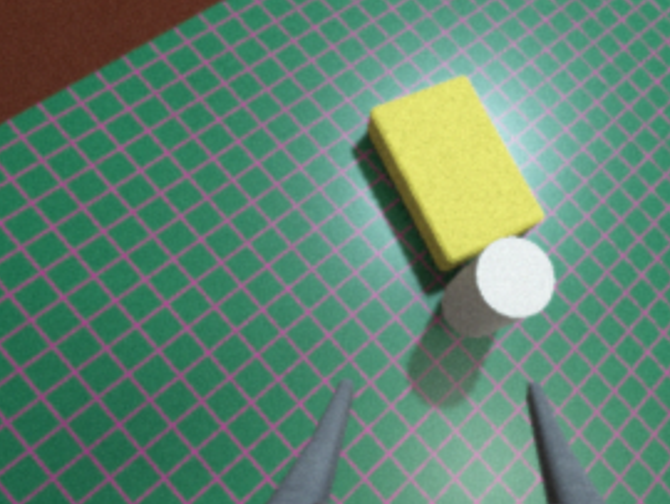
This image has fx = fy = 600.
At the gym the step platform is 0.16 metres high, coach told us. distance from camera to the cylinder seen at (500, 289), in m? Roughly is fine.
Roughly 0.27 metres.

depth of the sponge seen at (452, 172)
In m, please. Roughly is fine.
Roughly 0.33 metres.

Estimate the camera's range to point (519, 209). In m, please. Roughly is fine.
Roughly 0.33 metres.

